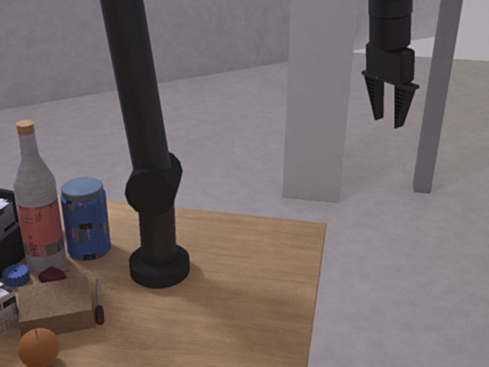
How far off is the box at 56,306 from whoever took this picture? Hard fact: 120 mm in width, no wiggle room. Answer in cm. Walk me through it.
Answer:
Actual size = 12.0 cm, as given
Edge pixels: (18, 314), (90, 302)
Size in the image = √((90 - 18)² + (314 - 302)²) = 73 px
Focal length ≈ 630 px
Distance = focal length × actual size / size in the image = 630 × 12.0 / 73 = 103.6 cm
